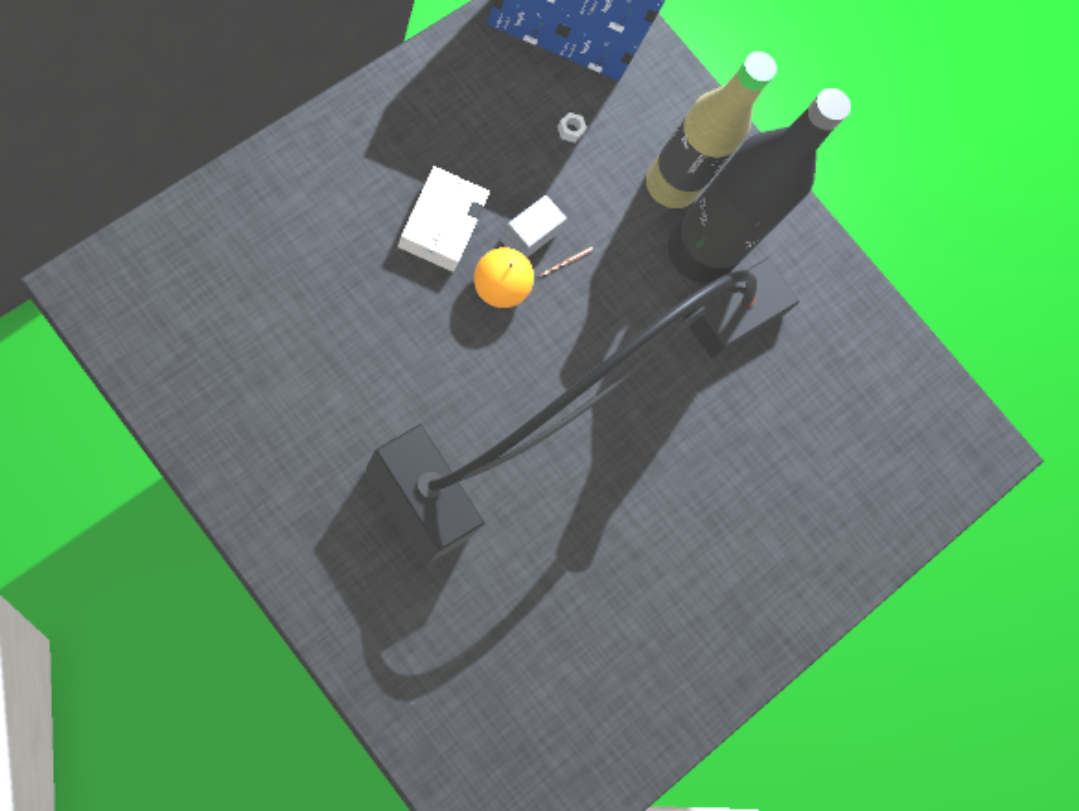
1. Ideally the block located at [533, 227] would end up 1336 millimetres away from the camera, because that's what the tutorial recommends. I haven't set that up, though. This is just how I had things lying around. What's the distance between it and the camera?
1290 millimetres
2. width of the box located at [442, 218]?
60 millimetres
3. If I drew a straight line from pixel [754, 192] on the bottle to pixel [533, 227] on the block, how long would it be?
227 millimetres
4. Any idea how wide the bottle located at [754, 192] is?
73 millimetres
